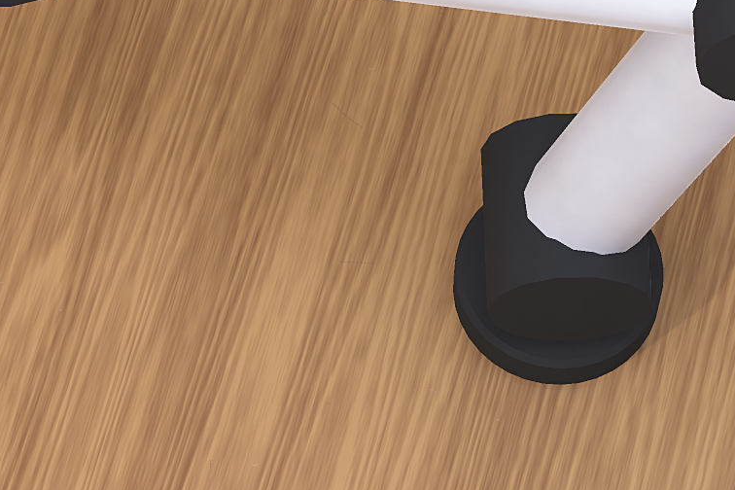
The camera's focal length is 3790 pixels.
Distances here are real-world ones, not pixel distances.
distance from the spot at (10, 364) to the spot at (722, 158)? 0.48 m
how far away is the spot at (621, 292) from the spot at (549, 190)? 0.08 m
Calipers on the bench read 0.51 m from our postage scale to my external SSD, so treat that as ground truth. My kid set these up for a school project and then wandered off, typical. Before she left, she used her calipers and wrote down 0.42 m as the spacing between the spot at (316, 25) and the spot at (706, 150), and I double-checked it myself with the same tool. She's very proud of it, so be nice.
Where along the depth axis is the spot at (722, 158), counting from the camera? 2.44 m
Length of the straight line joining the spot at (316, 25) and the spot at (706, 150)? 0.42 m
